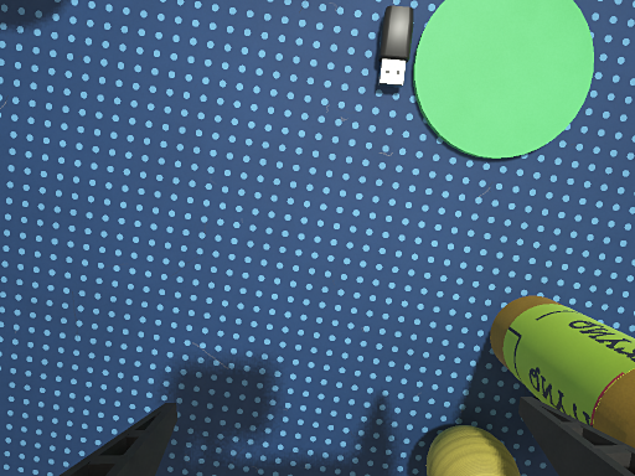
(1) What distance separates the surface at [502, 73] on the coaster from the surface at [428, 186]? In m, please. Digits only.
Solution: 0.07
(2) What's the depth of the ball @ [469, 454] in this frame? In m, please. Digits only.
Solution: 0.17
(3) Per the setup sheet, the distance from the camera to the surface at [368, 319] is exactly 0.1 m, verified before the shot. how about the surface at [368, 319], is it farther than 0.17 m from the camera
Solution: no
